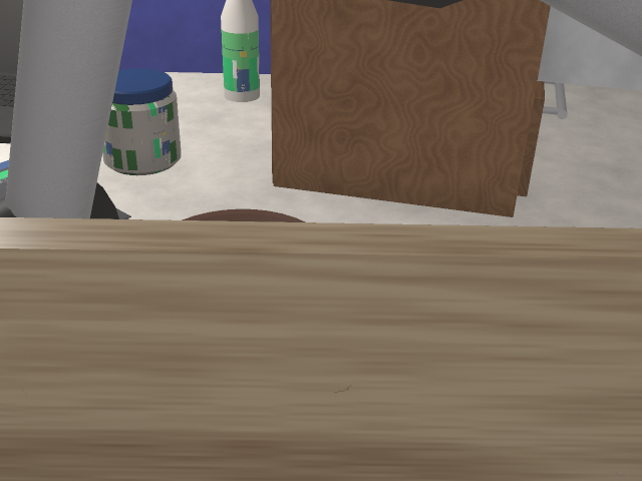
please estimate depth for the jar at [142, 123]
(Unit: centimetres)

82 cm

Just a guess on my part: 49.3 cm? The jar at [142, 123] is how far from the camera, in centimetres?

82 cm

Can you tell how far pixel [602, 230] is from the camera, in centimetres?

25.8 cm

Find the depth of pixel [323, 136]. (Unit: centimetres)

79.6 cm

